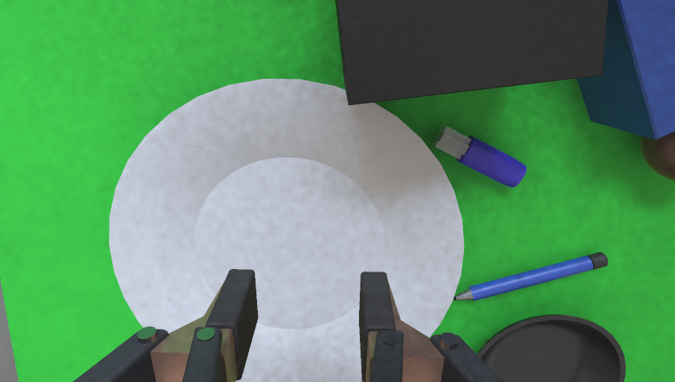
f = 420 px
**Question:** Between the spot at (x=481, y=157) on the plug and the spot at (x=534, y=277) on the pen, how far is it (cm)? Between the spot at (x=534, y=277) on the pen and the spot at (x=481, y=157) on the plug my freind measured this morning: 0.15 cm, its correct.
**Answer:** That 0.15 cm doesn't fit this picture. I'd estimate 8.2 cm.

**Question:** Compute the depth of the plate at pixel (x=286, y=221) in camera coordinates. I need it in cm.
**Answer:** 23.1 cm

